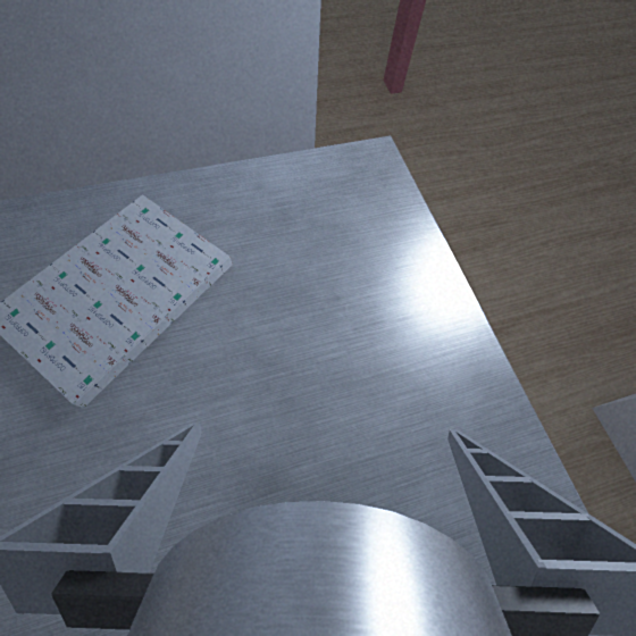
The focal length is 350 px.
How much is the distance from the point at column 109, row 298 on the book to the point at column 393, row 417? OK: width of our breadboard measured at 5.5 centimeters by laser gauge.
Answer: 28.1 centimeters.
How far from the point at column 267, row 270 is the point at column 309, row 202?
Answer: 10.2 centimeters.
